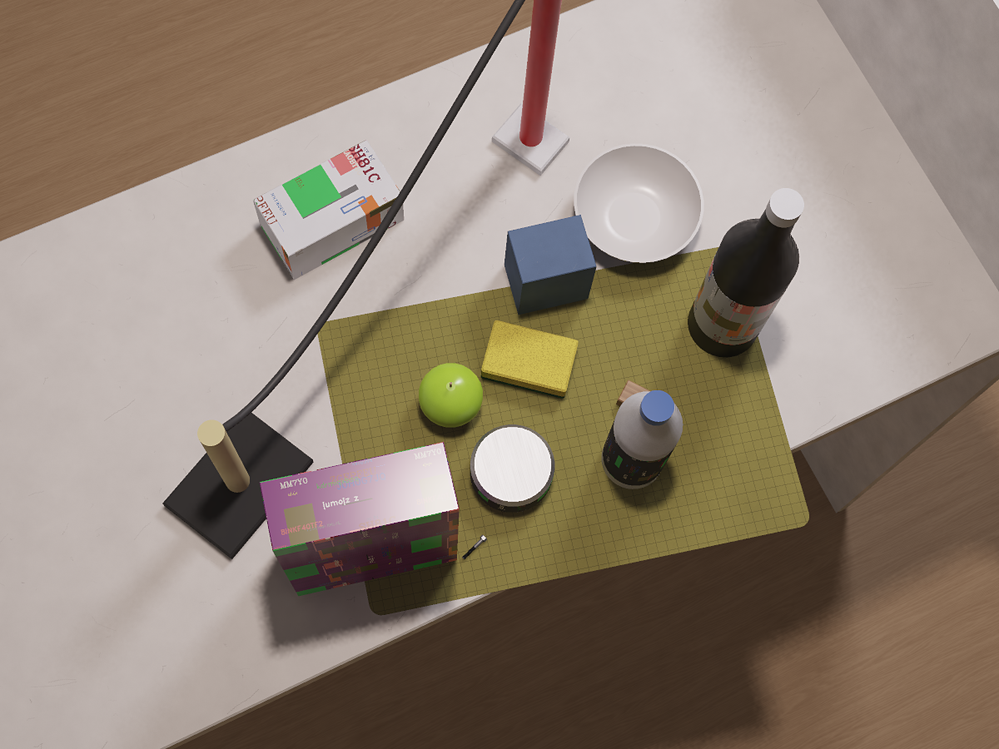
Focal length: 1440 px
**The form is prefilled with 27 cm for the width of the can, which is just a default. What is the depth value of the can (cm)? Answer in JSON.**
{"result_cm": 144}

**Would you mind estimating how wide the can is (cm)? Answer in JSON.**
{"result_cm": 8}

